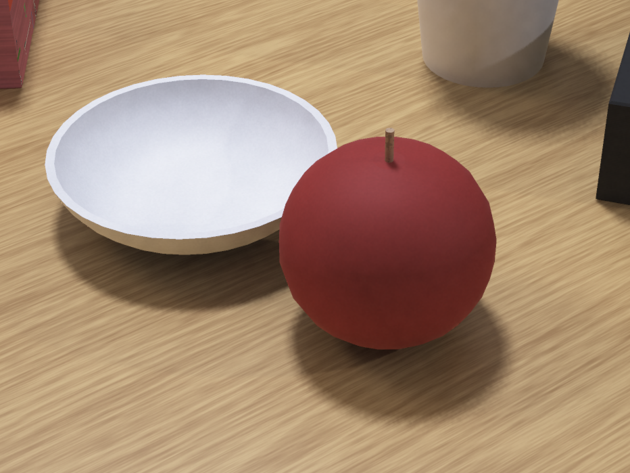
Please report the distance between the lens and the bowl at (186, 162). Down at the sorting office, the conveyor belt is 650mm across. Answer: 500mm
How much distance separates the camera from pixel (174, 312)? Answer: 441mm
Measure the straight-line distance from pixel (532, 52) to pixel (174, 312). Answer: 187mm
